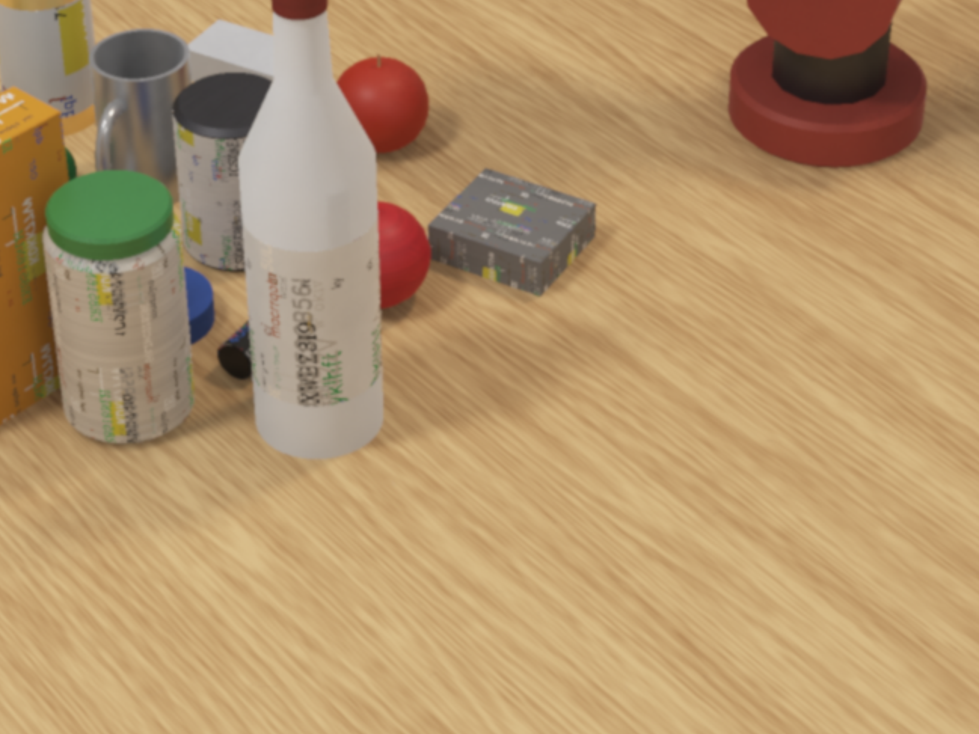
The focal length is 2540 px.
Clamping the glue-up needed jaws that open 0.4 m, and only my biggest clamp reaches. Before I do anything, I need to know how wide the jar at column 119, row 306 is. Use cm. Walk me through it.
Depth ≈ 144.9 cm
Endpoints: (51, 313), (186, 300)
Apparent size = √((186 - 51)² + (313 - 300)²) = 136 px
True size = depth · apparent size / focal length = 144.9 · 136 / 2540 = 7.8 cm
